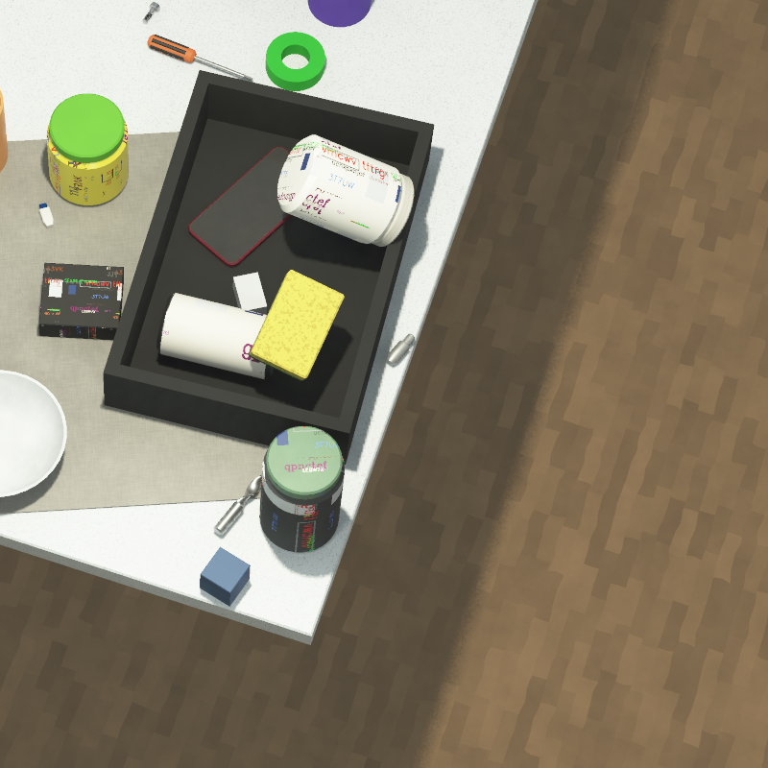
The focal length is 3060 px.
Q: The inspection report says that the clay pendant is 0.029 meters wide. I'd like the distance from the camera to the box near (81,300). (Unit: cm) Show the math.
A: Actual size ≈ 8.4 cm
Endpoints: (42, 299), (121, 303)
Apparent size = √((121 − 42)² + (303 − 299)²) = 79 px
Distance from the camera = focal length × actual size ÷ apparent size = 3060 × 8.4 ÷ 79 = 325.4 cm
